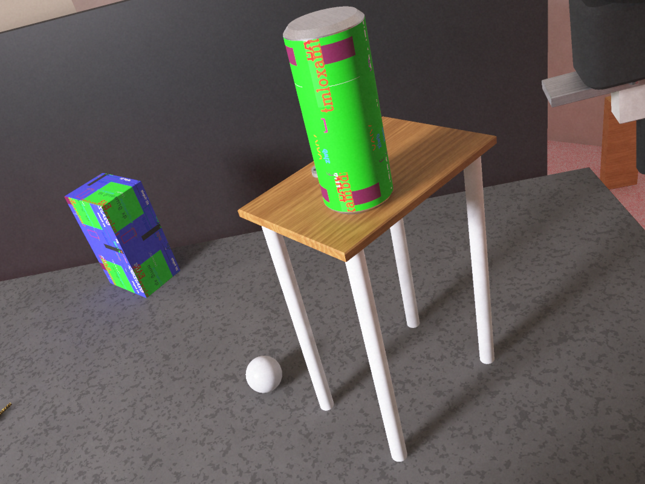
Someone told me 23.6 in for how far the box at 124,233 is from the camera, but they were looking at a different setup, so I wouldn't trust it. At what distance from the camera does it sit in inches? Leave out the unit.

30.7

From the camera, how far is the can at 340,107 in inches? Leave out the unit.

14.6

